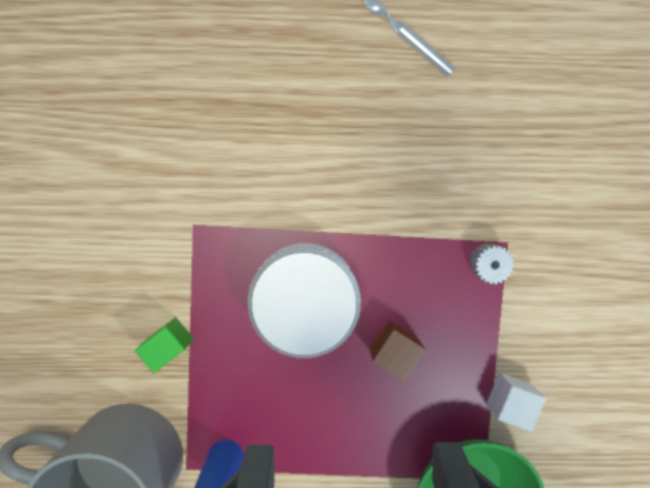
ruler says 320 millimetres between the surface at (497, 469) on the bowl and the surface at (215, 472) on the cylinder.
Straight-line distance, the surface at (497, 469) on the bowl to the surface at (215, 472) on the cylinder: 320 millimetres.
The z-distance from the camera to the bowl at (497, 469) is 597 millimetres.
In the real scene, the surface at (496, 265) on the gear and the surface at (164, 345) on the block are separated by 359 millimetres, point to point.
